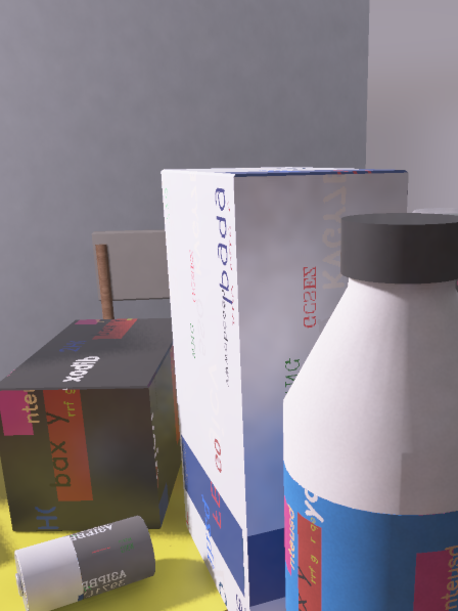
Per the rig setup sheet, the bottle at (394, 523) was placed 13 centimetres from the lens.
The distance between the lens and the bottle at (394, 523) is 13 centimetres.
